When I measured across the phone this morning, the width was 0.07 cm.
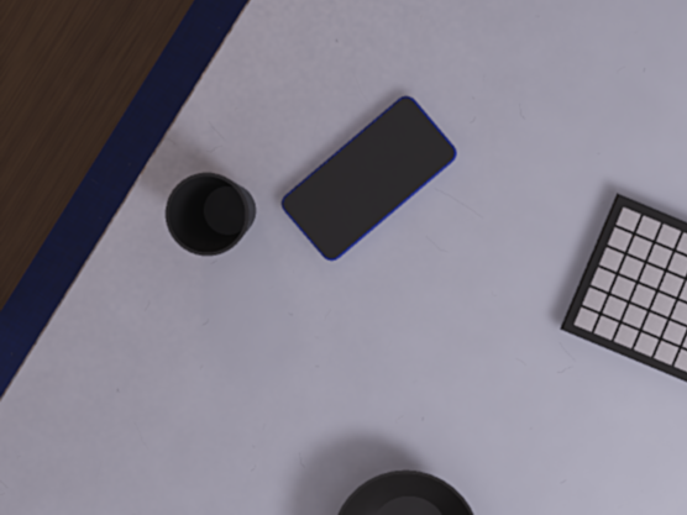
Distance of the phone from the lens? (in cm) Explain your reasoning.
0.07 cm can't be right, so I'll go by the picture.
Physical size: about 7.1 cm
Endpoints: (342, 147), (395, 209)
Size in pixels = sqrt((395 - 342)^2 + (209 - 147)^2) = 82 px
Focal length: about 1630 px
Depth = focal length * physical size / size in pixels = 1630 * 7.1 / 82 = 141.1 cm
